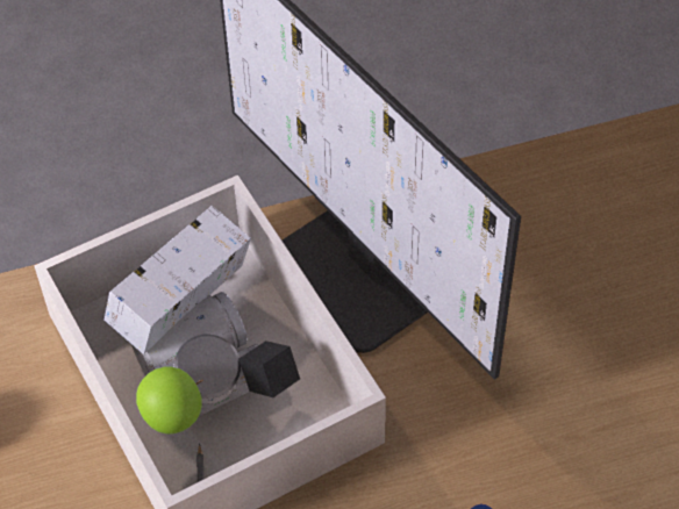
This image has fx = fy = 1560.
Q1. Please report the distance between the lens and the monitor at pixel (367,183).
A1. 1.97 m.

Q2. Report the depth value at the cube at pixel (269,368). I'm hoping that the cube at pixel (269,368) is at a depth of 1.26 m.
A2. 1.97 m.

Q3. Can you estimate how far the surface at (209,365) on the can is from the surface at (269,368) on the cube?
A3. 0.08 m.

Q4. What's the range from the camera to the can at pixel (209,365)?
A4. 1.99 m.

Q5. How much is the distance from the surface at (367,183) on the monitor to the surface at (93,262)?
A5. 0.4 m.

